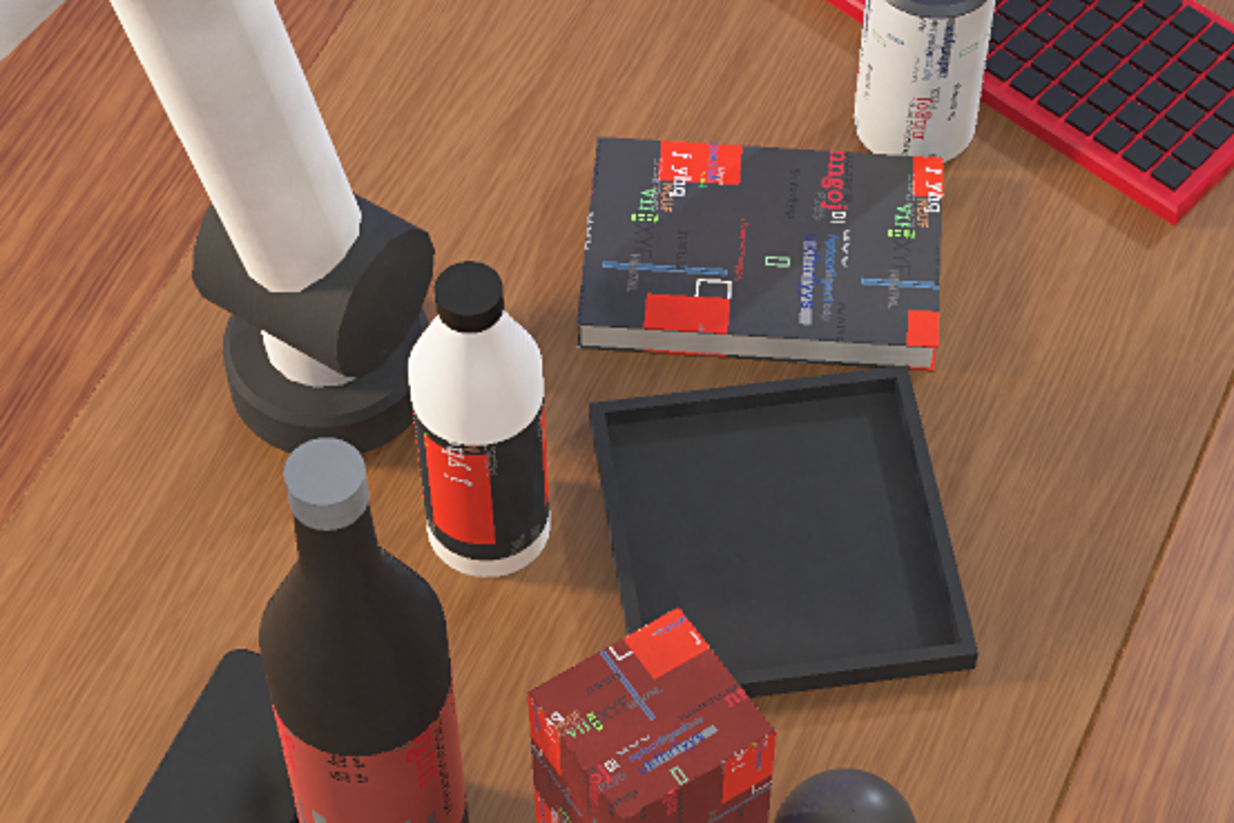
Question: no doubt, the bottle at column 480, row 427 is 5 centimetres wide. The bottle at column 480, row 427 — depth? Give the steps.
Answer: True size ~ 5.0 cm (your figure)
Edge pixels: (415, 424), (544, 413)
Apparent size = sqrt((544 - 415)**2 + (424 - 413)**2) = 129 px
Focal length ~ 2730 px
Distance from the camera = focal length * true size / apparent size = 2730 * 5.0 / 129 = 105.8 cm
